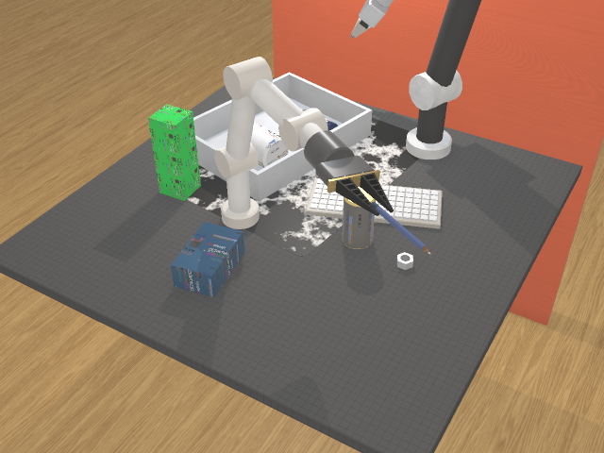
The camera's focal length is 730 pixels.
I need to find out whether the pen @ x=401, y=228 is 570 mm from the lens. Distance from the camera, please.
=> approx. 1124 mm
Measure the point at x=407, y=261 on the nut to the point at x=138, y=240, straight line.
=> approx. 580 mm
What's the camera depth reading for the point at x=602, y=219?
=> approx. 2800 mm
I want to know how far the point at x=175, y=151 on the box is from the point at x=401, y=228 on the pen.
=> approx. 678 mm
